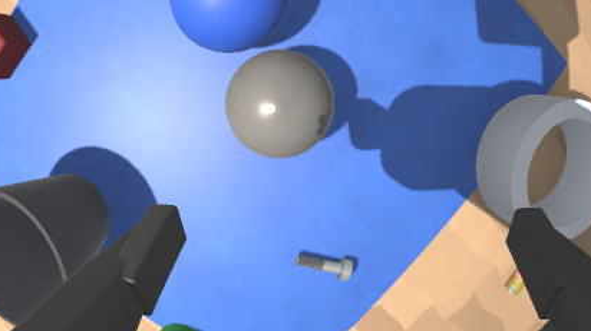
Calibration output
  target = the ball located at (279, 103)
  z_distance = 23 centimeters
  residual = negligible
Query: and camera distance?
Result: 23 centimeters
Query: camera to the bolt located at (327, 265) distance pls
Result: ~32.5 centimeters
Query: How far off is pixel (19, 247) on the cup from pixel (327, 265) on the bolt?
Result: ~28.3 centimeters
